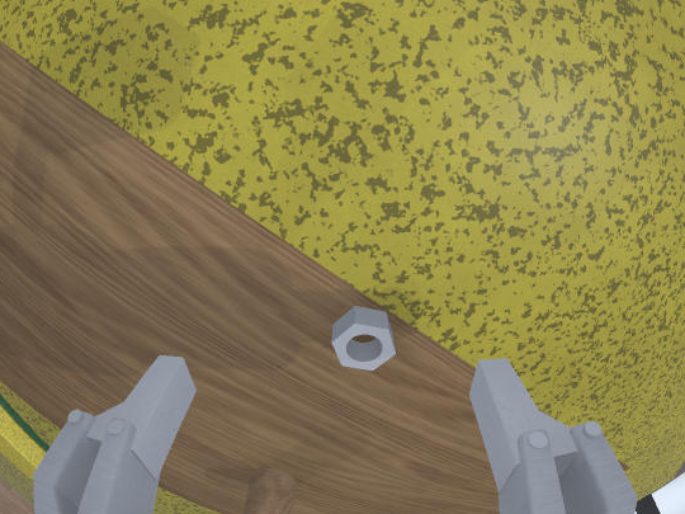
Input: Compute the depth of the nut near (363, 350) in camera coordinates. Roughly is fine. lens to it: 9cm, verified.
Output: 9cm
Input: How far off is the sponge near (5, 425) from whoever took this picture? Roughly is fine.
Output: 12cm
